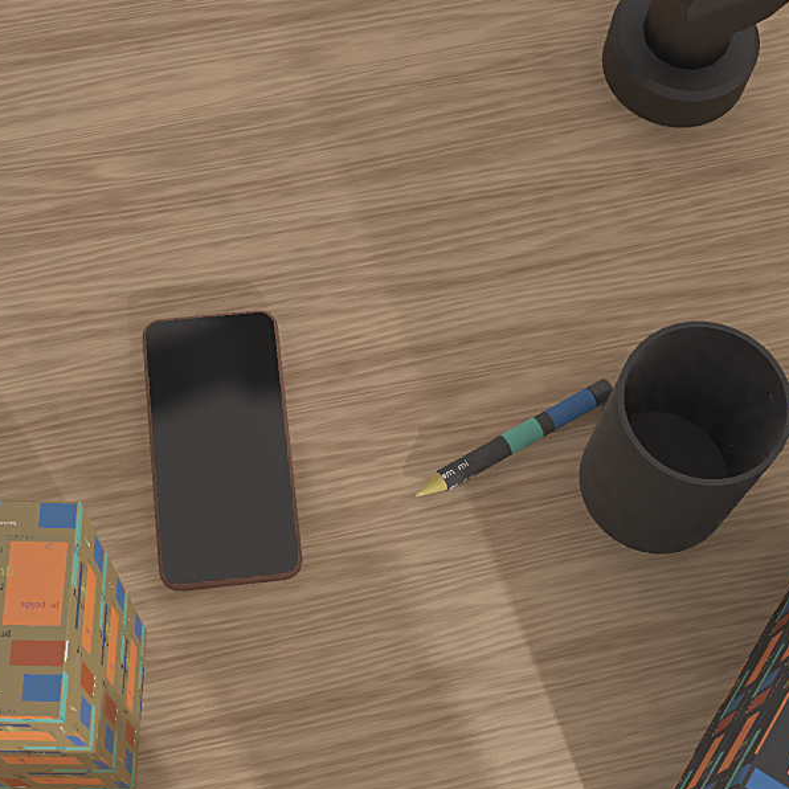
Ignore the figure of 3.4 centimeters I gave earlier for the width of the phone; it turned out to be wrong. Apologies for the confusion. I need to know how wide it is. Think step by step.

Distance ≈ 76.5 cm
Edge pixels: (151, 457), (288, 443)
Apparent size = √((288 − 151)² + (457 − 443)²) = 138 px
Focal length ≈ 1460 px
True size = distance × apparent size / focal length = 76.5 × 138 / 1460 = 7.2 cm
